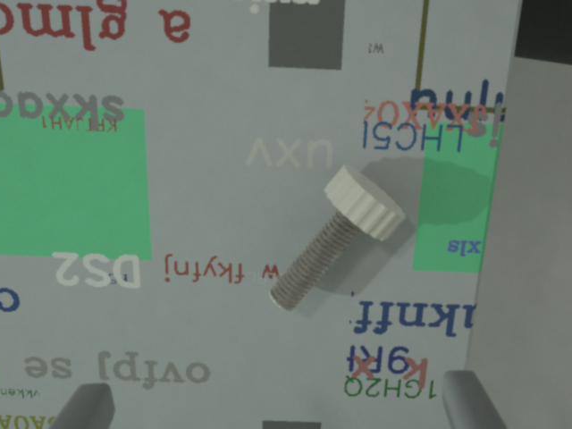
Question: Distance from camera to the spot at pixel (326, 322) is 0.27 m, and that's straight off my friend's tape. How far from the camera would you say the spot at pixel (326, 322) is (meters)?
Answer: 0.27 m

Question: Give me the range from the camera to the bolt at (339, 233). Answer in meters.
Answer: 0.232 m

